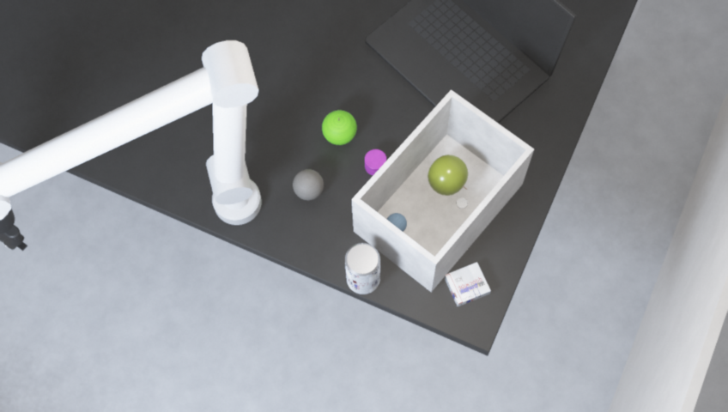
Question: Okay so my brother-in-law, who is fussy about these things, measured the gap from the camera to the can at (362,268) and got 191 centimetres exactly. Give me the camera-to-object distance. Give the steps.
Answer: Depth ≈ 191.0 cm (your figure)
No estimate is needed, so the answer is 191.0 cm.
